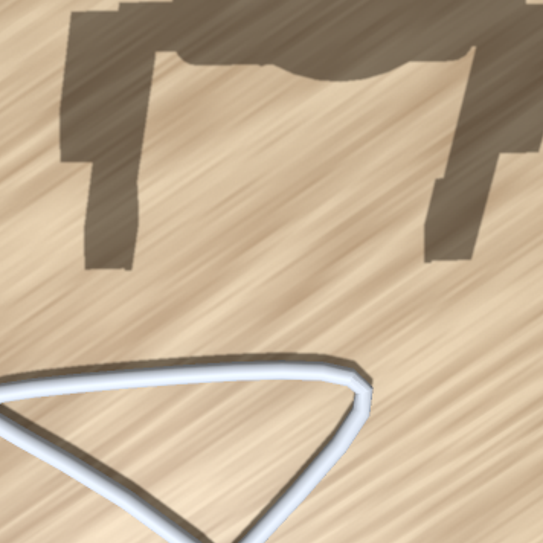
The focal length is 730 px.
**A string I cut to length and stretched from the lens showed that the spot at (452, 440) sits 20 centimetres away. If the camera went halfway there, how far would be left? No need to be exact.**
10 centimetres

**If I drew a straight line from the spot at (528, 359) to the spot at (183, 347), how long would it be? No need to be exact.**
9 centimetres

